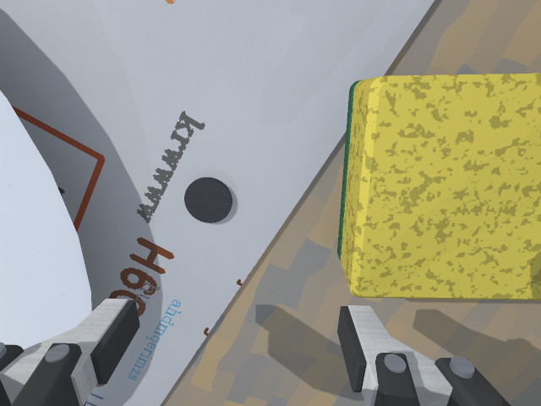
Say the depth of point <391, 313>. 13.2 cm.
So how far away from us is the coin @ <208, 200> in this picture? Close to 11.3 cm.
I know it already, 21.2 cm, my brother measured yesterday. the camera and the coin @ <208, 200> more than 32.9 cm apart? no
